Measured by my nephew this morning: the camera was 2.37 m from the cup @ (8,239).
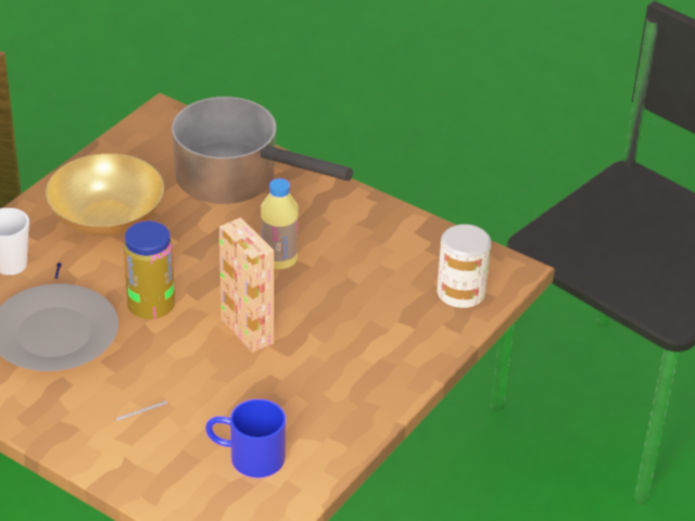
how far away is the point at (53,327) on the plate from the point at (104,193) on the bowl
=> Straight line: 0.29 m.
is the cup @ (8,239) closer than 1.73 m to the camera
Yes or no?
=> no
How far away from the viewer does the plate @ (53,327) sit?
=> That's 2.34 m.
